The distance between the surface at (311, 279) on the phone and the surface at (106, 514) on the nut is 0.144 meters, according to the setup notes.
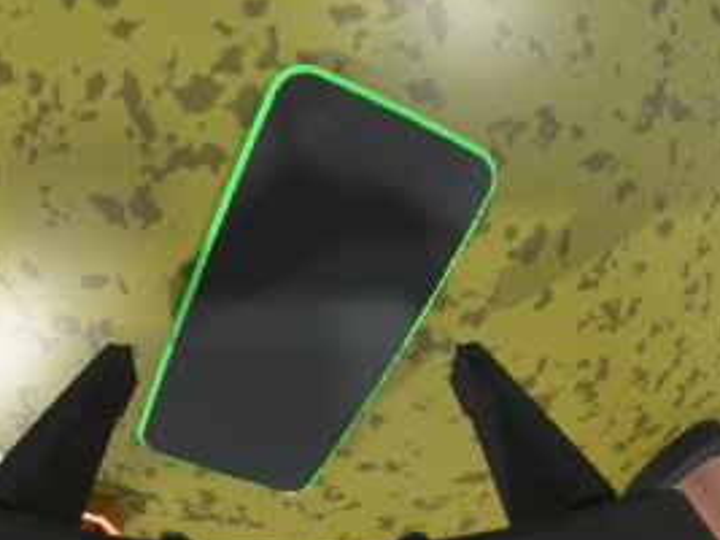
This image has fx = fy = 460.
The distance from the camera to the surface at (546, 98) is 0.128 meters.
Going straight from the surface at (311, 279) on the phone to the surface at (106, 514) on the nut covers 0.144 meters.
